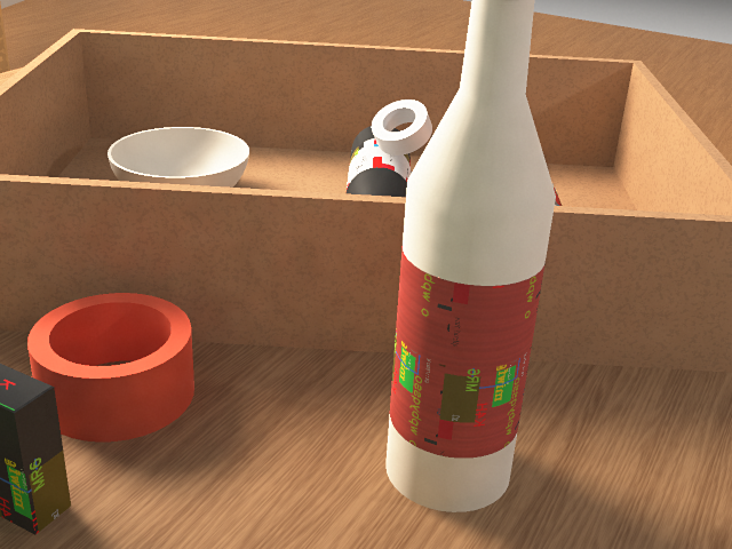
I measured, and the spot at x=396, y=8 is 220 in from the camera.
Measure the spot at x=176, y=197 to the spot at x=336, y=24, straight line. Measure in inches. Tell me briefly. 183.6 in
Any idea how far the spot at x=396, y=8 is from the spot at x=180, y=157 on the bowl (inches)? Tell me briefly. 188.9 in
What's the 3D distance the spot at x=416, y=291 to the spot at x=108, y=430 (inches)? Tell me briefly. 10.1 in
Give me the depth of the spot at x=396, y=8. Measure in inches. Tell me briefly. 220 in.
